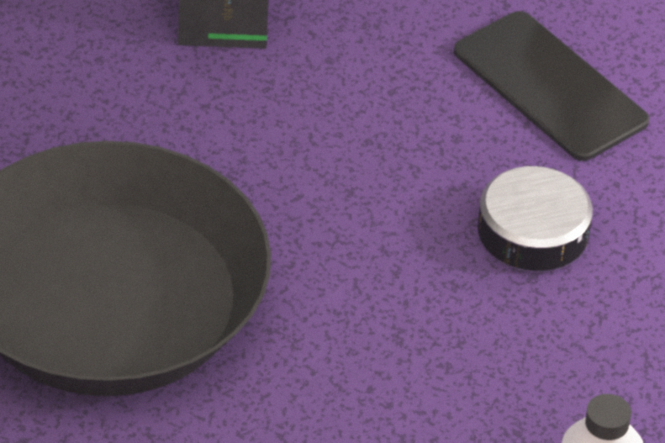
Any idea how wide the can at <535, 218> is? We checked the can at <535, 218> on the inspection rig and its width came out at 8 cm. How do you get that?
Real span ~ 8.0 cm (from the question)
There's nothing to calculate: the width is 8.0 cm.
